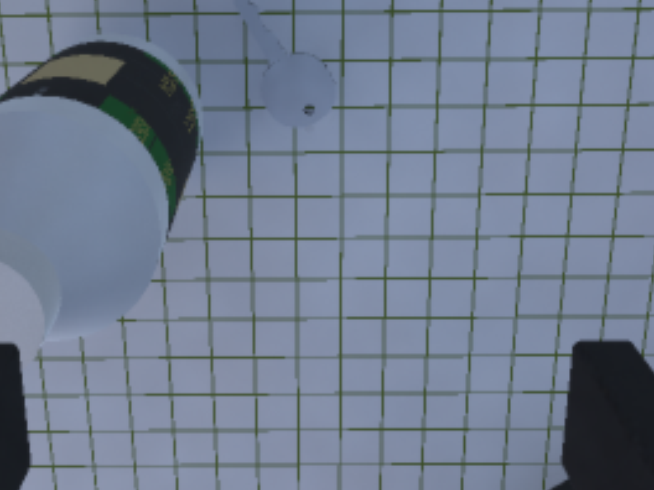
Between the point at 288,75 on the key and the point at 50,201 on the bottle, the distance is 13 centimetres.
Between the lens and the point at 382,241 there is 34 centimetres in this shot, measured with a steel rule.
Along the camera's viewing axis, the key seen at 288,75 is 31 centimetres out.
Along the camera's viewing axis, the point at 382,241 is 34 centimetres out.
